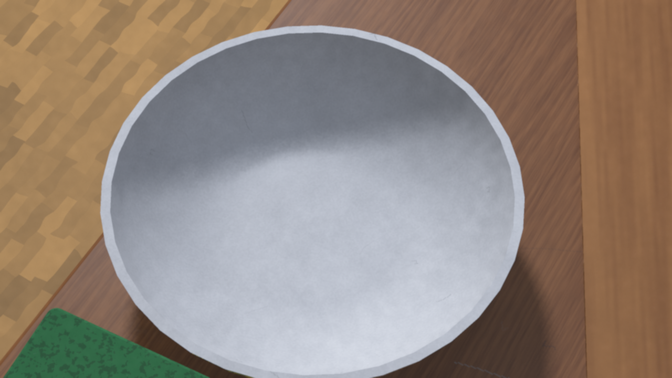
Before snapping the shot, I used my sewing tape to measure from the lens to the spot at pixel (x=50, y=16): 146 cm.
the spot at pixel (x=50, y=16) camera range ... 146 cm
